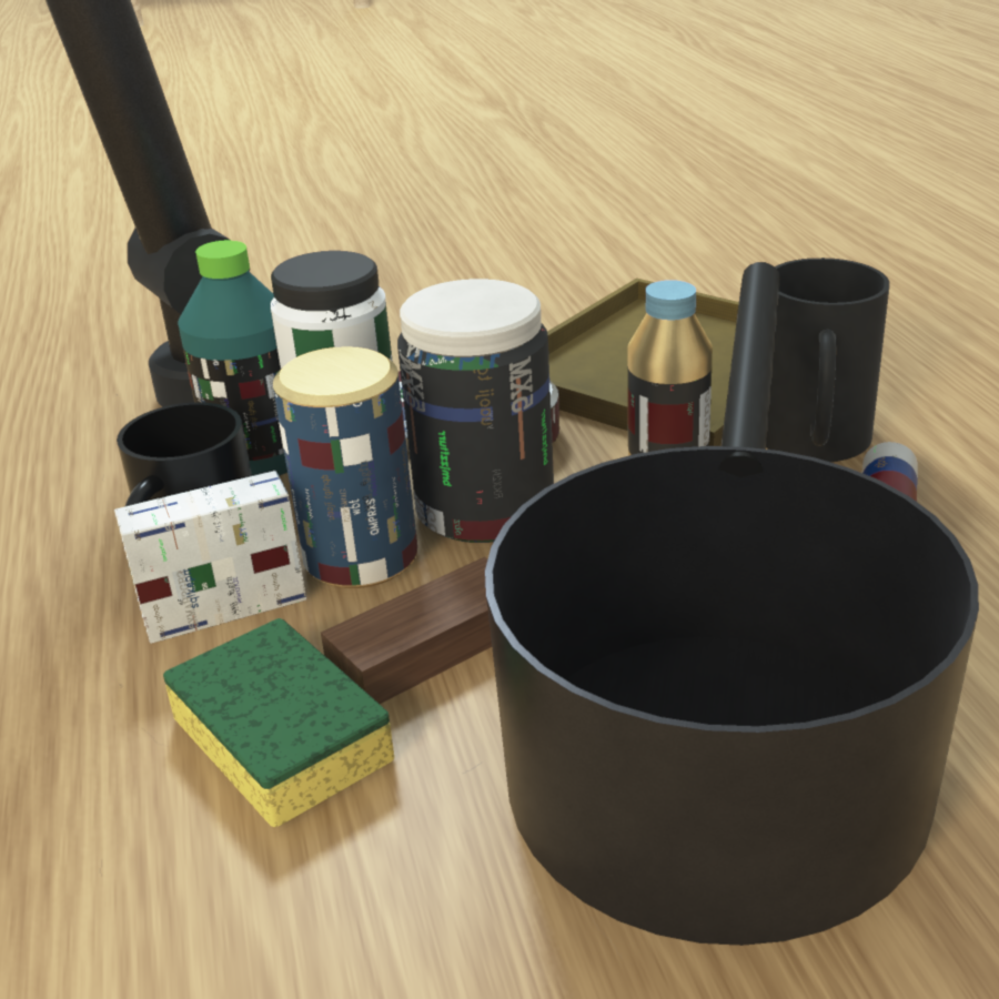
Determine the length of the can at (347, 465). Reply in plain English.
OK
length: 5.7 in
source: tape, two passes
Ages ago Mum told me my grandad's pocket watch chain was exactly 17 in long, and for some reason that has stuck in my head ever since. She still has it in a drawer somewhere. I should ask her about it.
Along its longest axis, the can at (347, 465) measures 5.7 in.
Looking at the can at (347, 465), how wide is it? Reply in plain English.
Edge to edge, the can at (347, 465) spans 2.7 in.
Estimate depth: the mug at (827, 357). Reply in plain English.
In camera coordinates, the mug at (827, 357) has a depth of 31.8 in.
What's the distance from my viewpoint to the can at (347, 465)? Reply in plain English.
The distance between the lens and the can at (347, 465) is 28.2 in.
